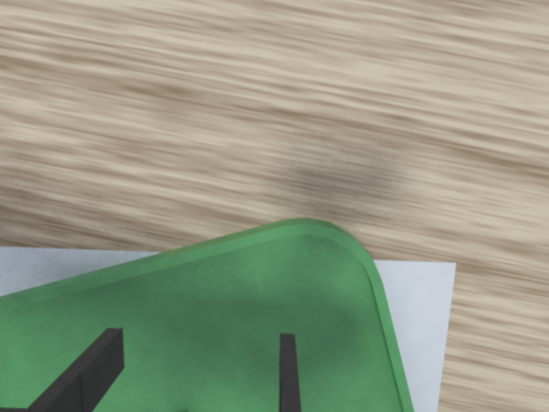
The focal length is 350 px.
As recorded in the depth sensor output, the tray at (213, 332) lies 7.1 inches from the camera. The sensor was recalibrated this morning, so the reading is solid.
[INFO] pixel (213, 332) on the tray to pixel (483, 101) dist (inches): 6.7
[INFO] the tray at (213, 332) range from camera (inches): 7.1
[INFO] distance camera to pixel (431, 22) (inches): 6
